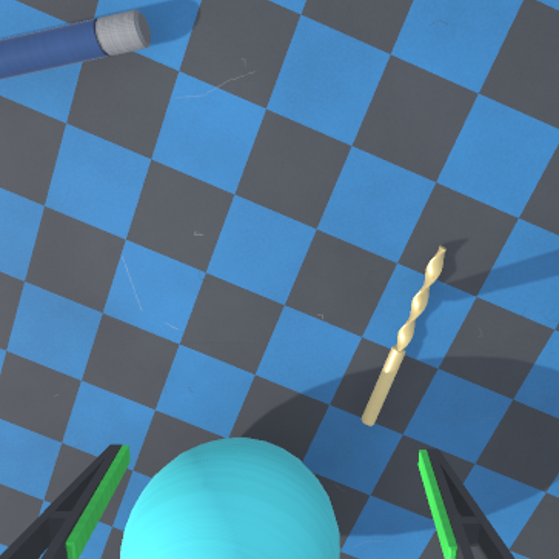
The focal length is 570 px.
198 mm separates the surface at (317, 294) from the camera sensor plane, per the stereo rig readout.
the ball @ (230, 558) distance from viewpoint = 158 mm
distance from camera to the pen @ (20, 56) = 177 mm
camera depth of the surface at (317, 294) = 198 mm
